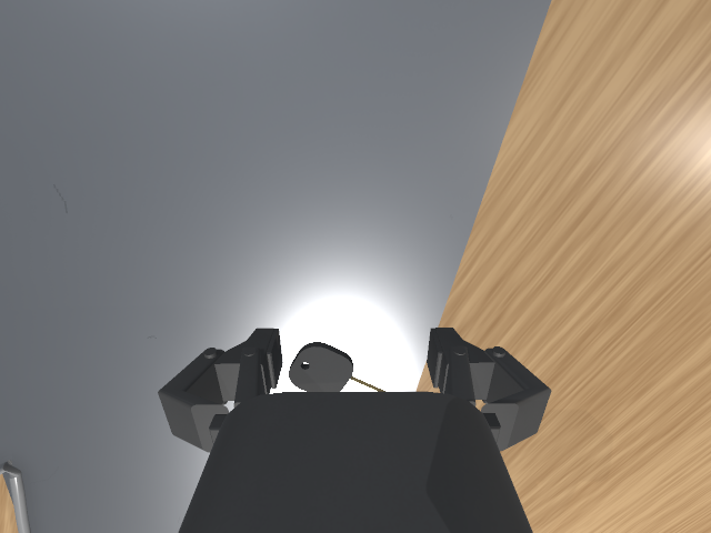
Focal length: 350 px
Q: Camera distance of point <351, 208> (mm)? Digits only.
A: 131
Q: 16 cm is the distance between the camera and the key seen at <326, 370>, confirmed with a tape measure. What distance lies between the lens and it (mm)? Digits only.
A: 160
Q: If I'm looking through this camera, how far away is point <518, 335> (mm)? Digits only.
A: 158
